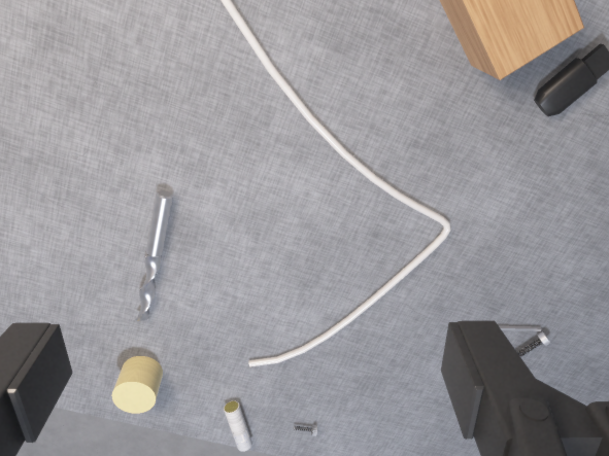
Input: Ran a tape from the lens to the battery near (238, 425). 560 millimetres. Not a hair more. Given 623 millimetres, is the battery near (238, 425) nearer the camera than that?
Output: Yes
